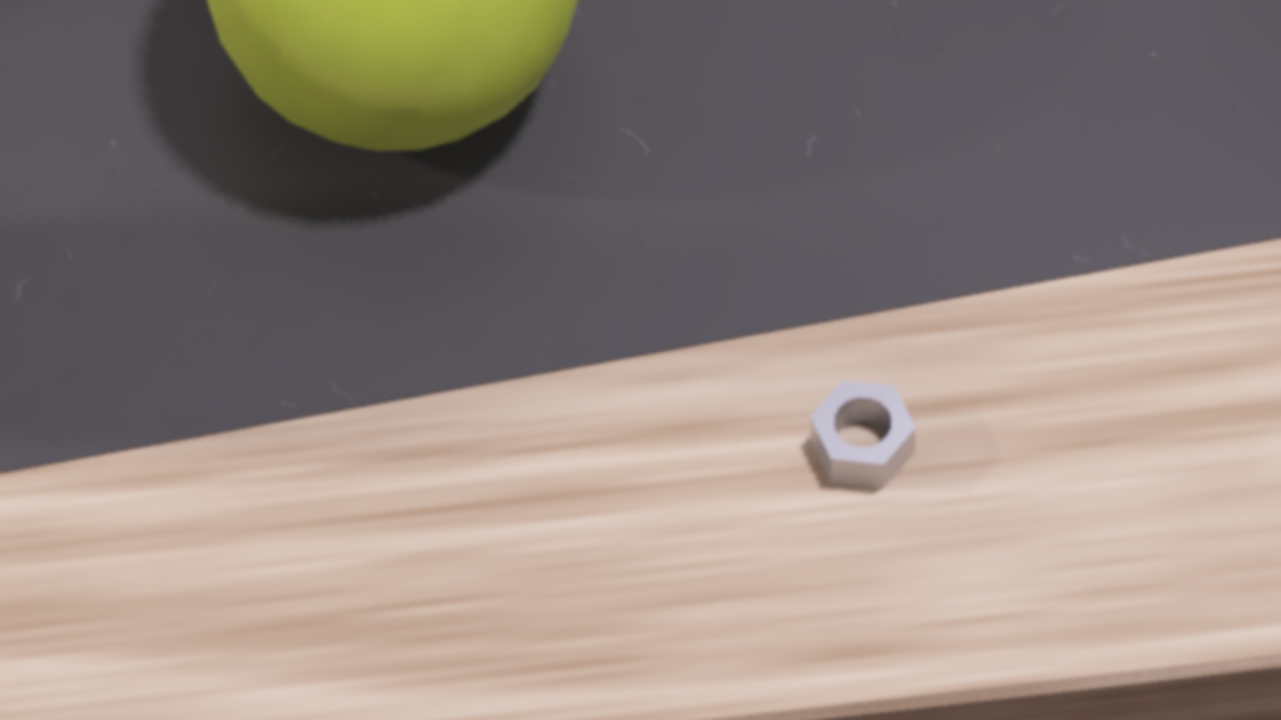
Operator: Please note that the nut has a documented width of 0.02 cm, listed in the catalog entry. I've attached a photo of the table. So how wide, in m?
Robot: It looks closer to 0.02 m, so I'd double-check that 0.02 cm.
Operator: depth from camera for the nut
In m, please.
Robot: roughly 1.68 m
